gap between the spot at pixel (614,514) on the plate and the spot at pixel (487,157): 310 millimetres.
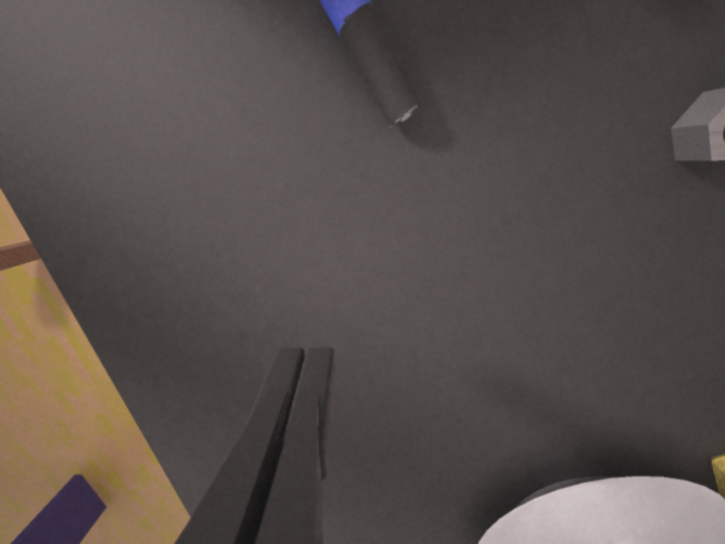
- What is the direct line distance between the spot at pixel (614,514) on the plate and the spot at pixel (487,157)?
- It's 310 millimetres, as stated.
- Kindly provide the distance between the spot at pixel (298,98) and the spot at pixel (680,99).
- 158 millimetres
